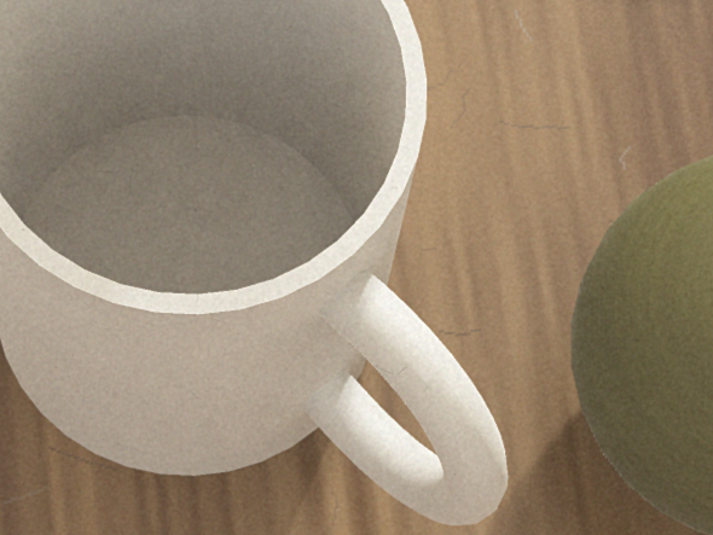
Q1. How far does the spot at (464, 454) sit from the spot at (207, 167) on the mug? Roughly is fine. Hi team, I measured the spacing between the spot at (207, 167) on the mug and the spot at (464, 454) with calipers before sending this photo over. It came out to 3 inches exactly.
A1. 3 inches

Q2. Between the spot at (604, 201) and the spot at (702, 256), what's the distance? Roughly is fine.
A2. 2 inches

